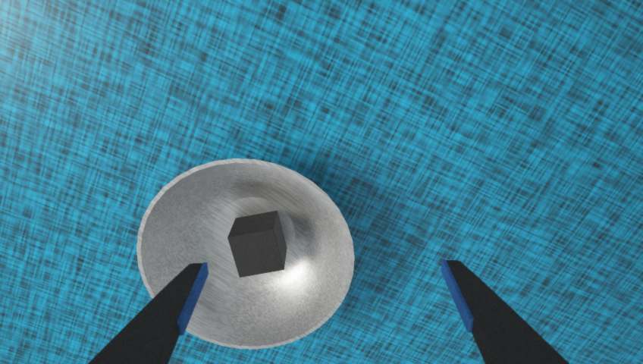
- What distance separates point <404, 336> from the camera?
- Approximately 400 millimeters.
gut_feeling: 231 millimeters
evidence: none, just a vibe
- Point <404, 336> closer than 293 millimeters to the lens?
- no
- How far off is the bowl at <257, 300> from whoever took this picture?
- The bowl at <257, 300> sits about 366 millimeters away.
